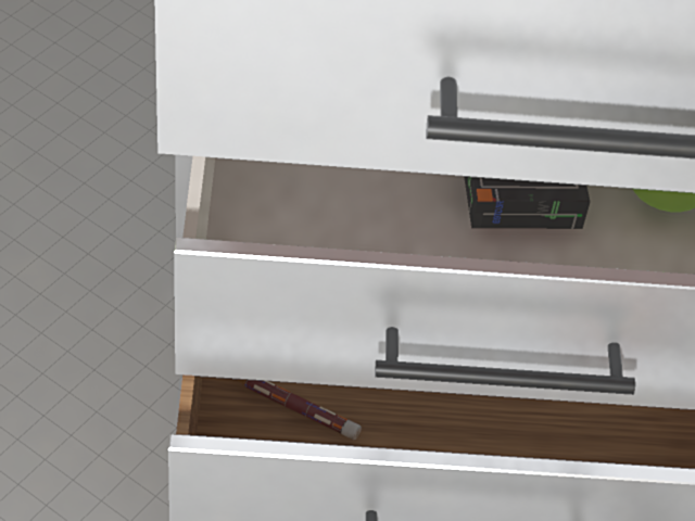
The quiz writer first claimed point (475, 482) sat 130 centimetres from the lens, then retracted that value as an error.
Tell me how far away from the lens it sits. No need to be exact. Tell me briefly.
Along the camera's viewing axis, point (475, 482) is 105 centimetres out.
